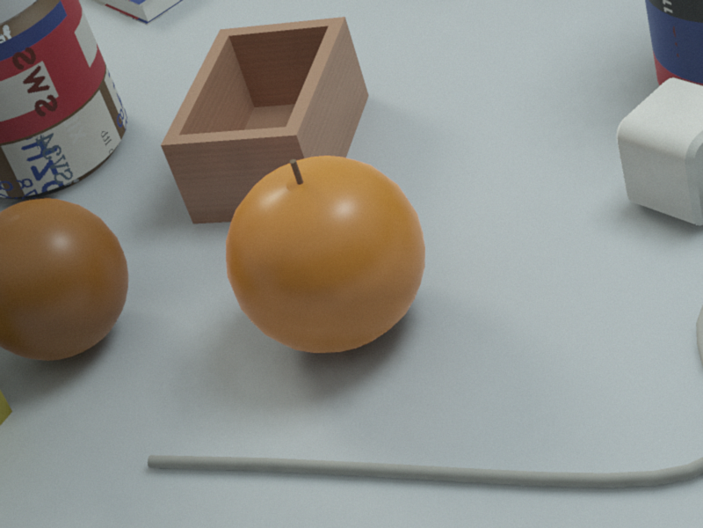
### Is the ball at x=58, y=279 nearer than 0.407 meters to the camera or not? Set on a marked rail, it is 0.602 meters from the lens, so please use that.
No

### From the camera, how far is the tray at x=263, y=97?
It's 0.746 meters away.

